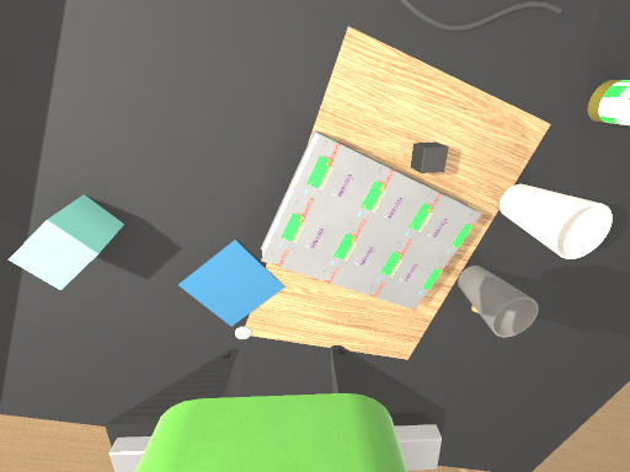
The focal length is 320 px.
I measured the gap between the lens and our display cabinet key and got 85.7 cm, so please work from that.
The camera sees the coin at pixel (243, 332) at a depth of 47.8 cm.
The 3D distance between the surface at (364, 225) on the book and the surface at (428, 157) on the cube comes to 10.8 cm.
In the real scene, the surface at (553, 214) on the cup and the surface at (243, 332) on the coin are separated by 42.8 cm, point to point.
